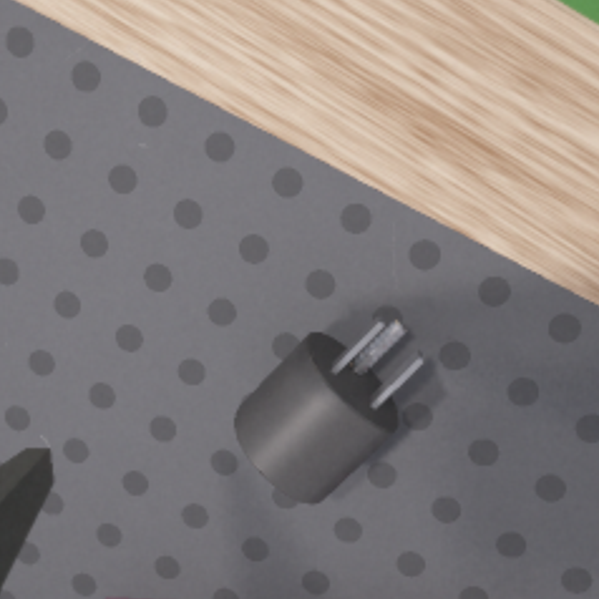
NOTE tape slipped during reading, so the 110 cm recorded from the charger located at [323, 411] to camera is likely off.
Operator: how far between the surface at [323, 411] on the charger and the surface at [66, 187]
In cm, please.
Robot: 9.5 centimetres
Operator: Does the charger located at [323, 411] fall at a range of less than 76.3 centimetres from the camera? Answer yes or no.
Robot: Yes
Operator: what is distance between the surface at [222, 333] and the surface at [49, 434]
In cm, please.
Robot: 6.4 centimetres
